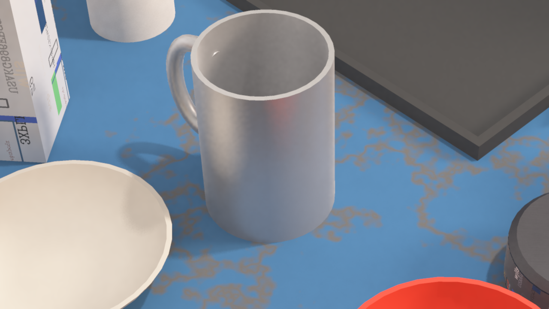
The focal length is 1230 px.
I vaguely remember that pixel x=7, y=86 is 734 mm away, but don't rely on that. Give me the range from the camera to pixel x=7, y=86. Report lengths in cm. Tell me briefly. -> Pixel x=7, y=86 sits 71.6cm from the camera.
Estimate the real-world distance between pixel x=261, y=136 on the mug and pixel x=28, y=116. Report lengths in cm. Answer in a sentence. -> A string stretched from pixel x=261, y=136 on the mug to pixel x=28, y=116 would measure 16.4cm.
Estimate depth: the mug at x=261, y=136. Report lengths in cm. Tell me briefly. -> The mug at x=261, y=136 sits 64.7cm from the camera.
